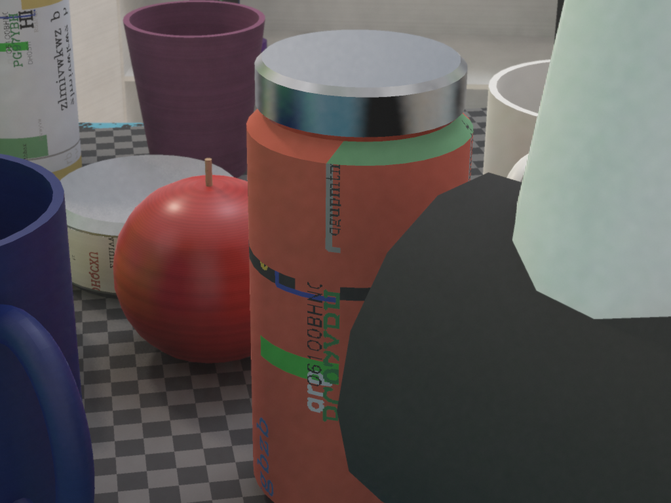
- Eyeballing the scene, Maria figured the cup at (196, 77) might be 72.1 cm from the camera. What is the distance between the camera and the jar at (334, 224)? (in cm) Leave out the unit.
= 34.5
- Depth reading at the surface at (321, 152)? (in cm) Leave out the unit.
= 34
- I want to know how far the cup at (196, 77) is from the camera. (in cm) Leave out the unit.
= 61.3
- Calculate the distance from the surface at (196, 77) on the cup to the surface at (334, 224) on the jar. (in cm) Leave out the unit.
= 28.6
